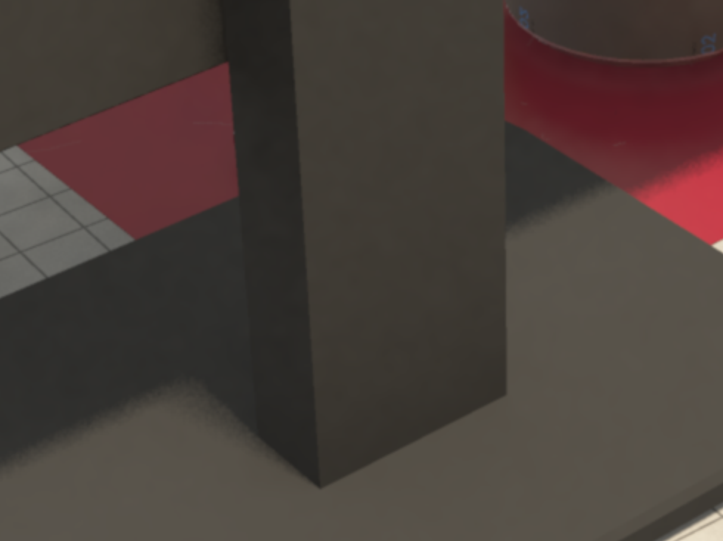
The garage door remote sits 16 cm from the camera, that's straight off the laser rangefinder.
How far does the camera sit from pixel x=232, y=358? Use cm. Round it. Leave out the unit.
62

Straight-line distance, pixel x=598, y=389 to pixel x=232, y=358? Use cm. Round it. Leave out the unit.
9

